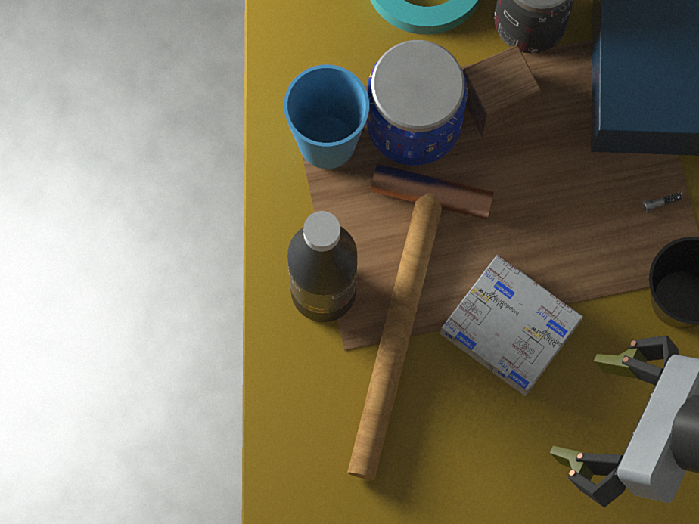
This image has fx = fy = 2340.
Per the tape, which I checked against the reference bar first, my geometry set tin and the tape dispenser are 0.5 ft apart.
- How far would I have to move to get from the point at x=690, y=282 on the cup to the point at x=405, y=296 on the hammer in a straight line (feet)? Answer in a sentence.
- That's roughly 0.9 ft.
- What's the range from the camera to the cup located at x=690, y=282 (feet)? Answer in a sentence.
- I'd say 7 ft.
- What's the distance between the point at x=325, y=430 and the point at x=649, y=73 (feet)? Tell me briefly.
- Somewhere around 1.4 ft.
